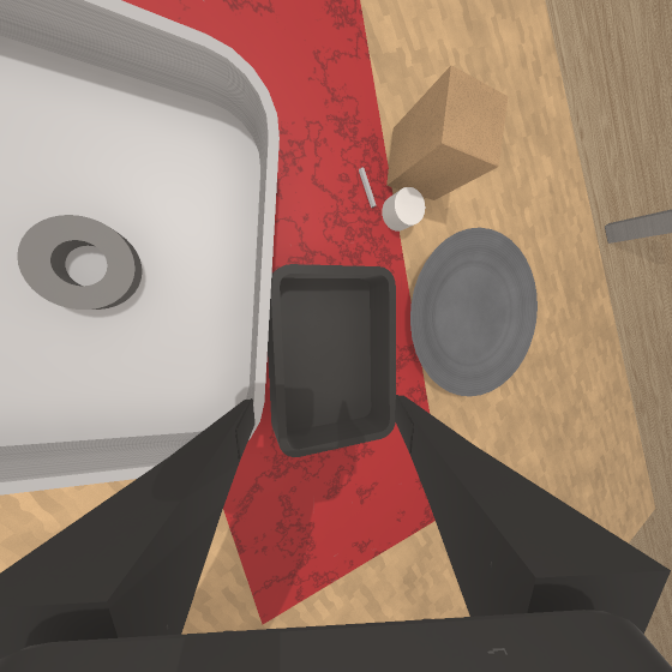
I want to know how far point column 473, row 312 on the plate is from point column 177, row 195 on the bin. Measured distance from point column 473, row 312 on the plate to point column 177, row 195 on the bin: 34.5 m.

34.5 m can't be right. It looks like about 34.5 centimetres.

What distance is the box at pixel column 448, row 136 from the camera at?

22.4 centimetres, roughly.

